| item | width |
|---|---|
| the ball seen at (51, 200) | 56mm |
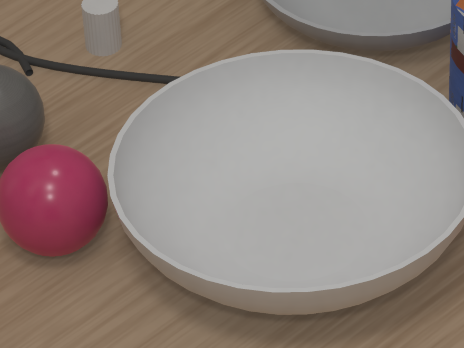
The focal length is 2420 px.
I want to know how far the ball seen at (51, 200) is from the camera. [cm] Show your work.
Real span = 5.6 cm (from the question)
Opposite edges: (10, 237), (93, 163)
Span in pixels = sqrt((93 - 10)^2 + (237 - 163)^2) = 111 px
Distance = focal length * real span / span in pixels = 2420 * 5.6 / 111 = 122.1 cm
